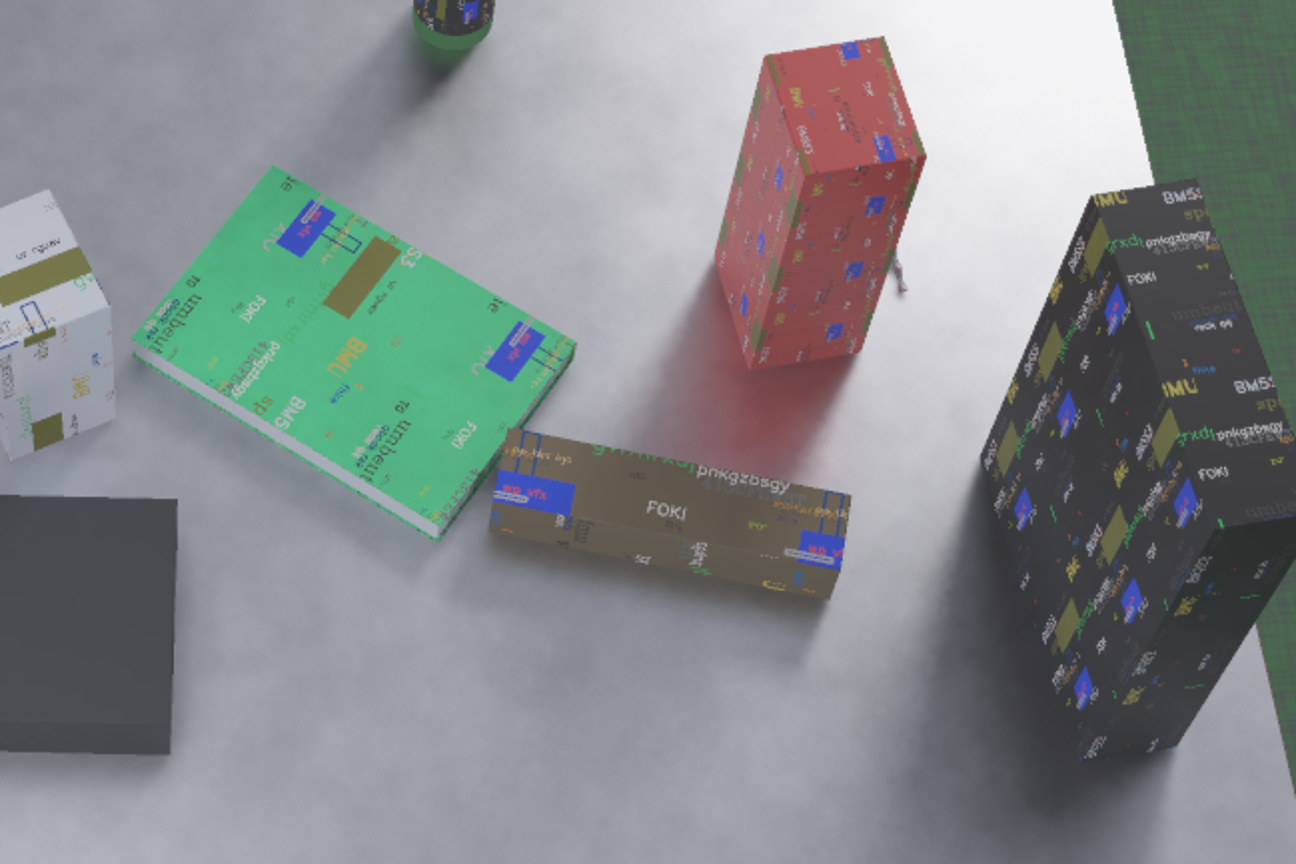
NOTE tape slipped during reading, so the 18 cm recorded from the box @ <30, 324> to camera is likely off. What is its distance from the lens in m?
1.8 m

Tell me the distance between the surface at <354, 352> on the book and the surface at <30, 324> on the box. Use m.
0.21 m

